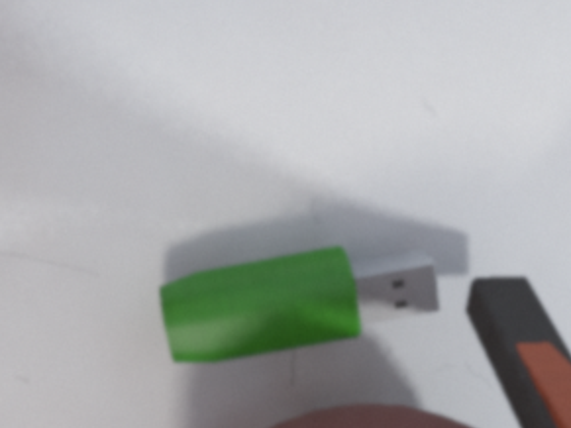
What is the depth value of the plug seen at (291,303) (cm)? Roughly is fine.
14 cm
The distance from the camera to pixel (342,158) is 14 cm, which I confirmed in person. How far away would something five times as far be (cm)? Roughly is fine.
70 cm
